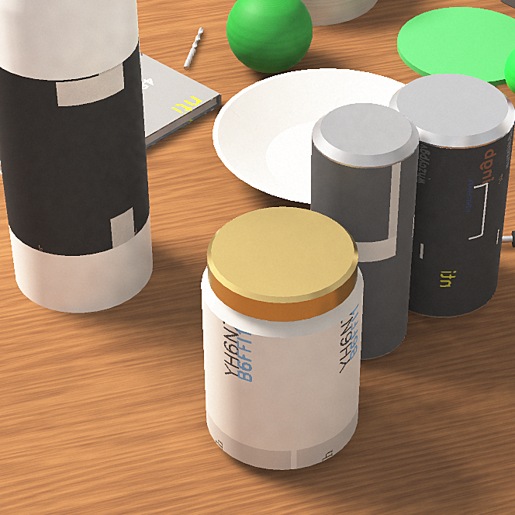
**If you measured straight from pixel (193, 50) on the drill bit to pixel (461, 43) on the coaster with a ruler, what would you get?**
I get 18.3 centimeters.

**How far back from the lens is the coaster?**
110.1 centimeters, roughly.

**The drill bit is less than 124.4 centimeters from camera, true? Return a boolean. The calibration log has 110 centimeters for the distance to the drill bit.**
true

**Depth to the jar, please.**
The camera is 74 centimeters from the jar.

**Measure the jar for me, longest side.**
13 centimeters.

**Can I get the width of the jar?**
7.5 centimeters

